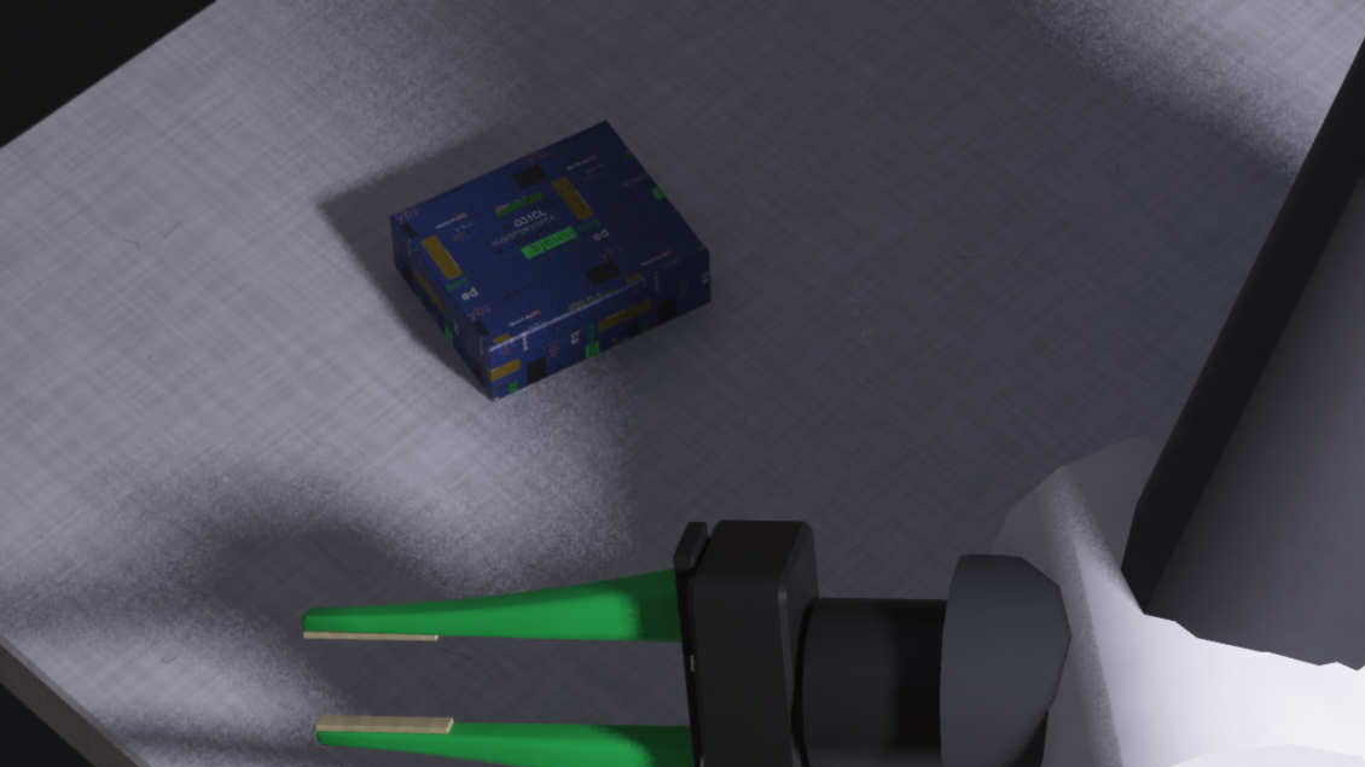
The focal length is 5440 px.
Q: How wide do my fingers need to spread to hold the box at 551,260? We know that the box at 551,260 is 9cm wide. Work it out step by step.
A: True size ≈ 9.0 cm (from the question)
No estimate is needed, so the answer is 9.0 cm.
